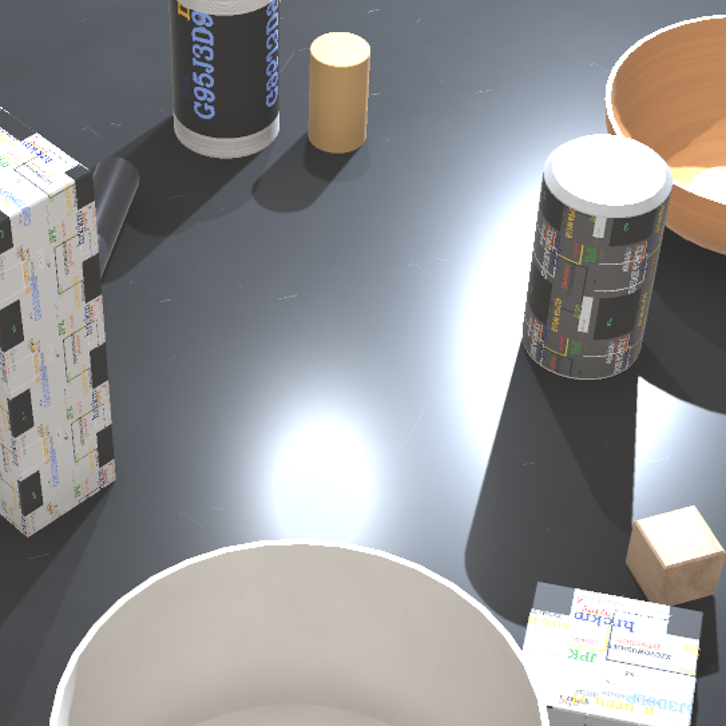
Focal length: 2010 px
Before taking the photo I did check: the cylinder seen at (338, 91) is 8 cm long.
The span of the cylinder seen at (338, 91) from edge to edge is 4 cm.
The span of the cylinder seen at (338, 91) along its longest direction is 8 cm.
